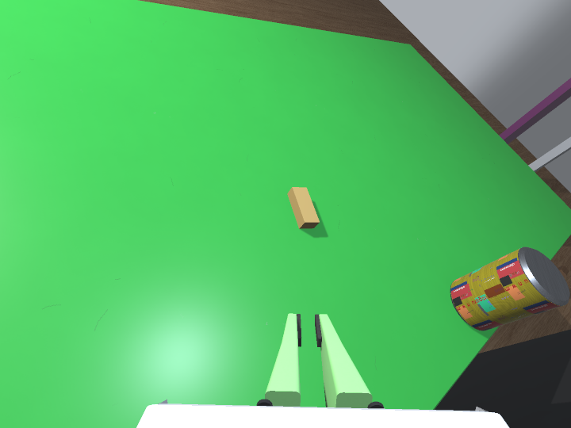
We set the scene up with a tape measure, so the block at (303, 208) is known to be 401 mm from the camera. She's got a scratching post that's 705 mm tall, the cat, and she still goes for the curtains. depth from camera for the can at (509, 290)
377 mm

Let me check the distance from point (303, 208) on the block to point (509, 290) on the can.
261 mm

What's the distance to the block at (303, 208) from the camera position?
401 mm

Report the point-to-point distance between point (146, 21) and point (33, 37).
168 mm

